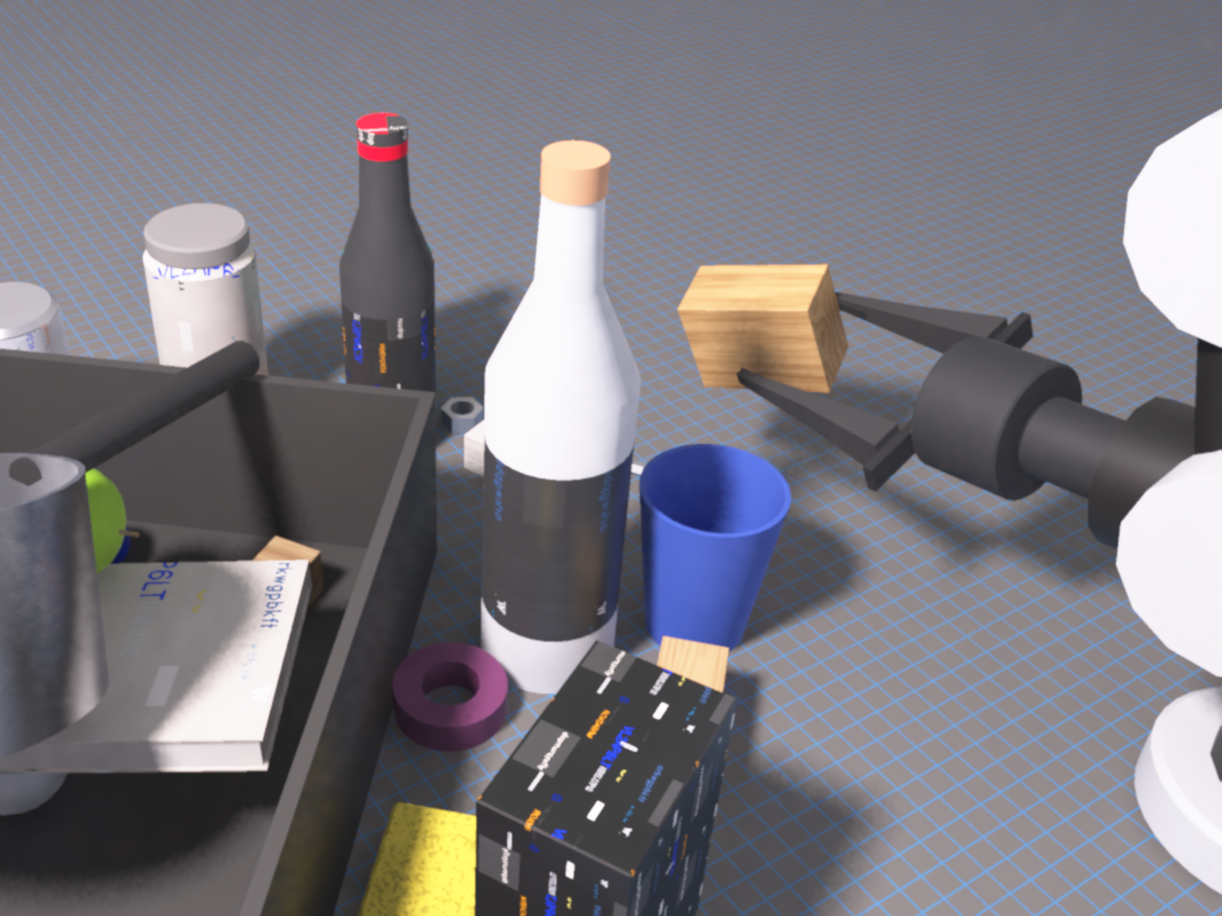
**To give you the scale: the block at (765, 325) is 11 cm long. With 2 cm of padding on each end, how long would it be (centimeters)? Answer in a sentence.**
That would be 15 cm.

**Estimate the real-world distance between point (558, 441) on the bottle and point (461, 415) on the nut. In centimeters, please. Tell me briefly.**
35.2 cm

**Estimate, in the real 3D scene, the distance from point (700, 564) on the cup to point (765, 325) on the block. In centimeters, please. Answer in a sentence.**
It comes to 18.7 cm.

